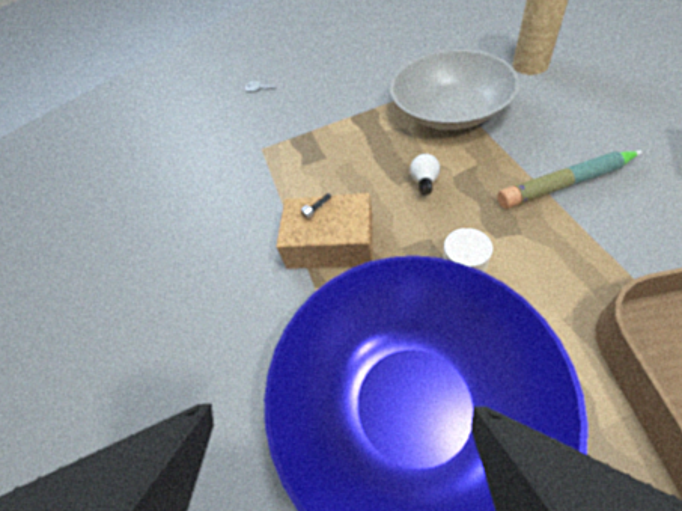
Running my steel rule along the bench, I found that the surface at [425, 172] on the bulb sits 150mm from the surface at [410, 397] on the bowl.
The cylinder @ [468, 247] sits 230mm from the camera.
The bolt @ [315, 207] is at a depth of 248mm.
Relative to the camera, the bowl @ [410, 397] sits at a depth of 203mm.
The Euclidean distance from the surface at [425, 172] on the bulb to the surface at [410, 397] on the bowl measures 150mm.
